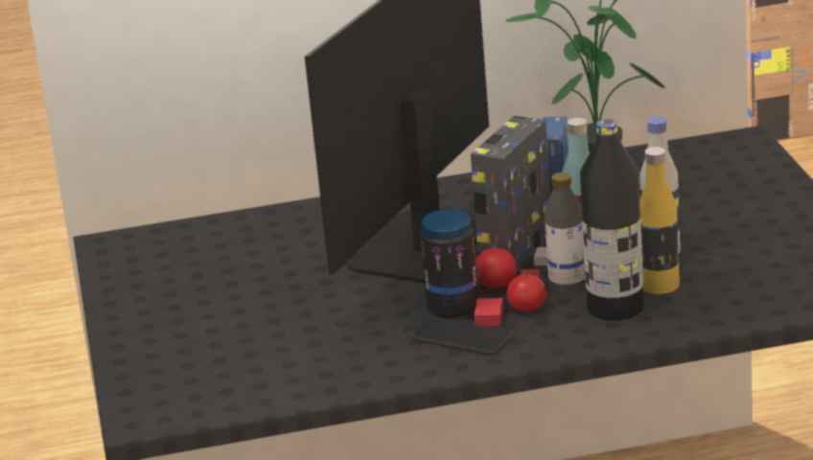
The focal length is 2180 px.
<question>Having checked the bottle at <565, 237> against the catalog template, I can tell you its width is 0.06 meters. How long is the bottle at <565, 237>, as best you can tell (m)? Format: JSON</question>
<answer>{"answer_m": 0.21}</answer>
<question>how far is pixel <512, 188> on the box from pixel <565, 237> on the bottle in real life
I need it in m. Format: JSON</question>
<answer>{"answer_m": 0.13}</answer>
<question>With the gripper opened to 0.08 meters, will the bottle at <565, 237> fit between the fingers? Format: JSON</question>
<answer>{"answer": true}</answer>
